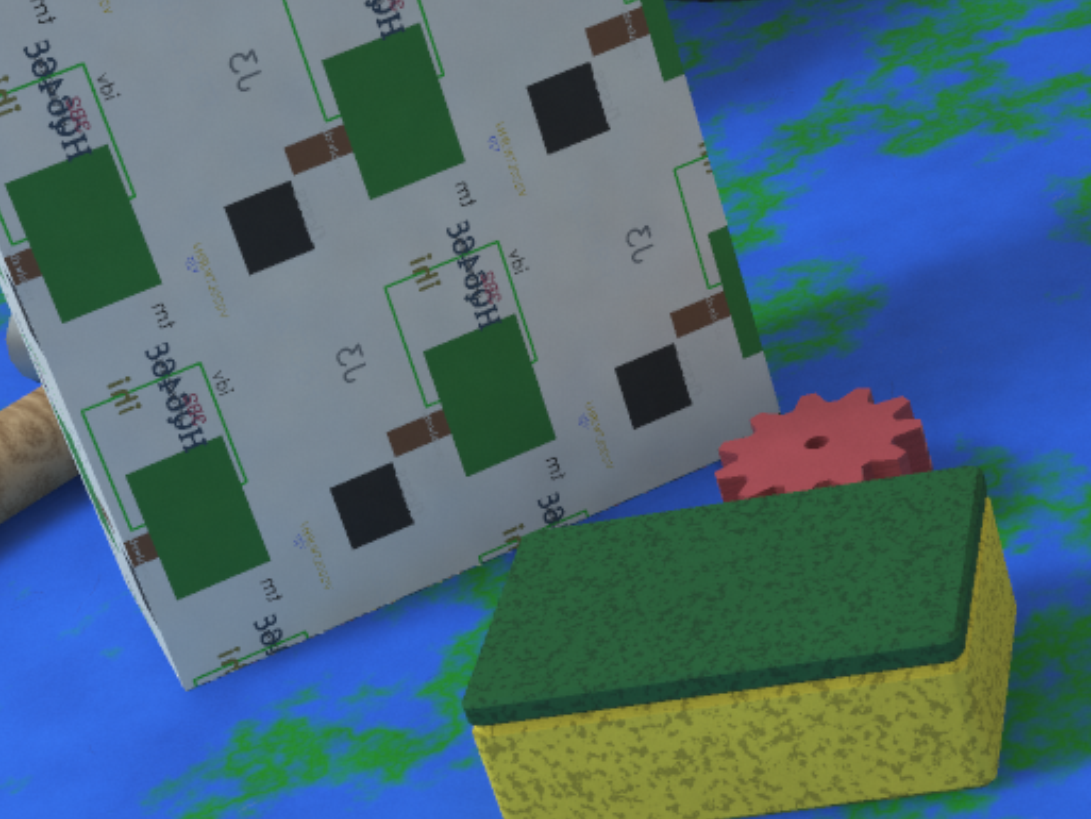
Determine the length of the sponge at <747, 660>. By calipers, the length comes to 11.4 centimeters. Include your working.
True size ≈ 11.4 cm (given)
No estimate is needed, so the answer is 11.4 cm.
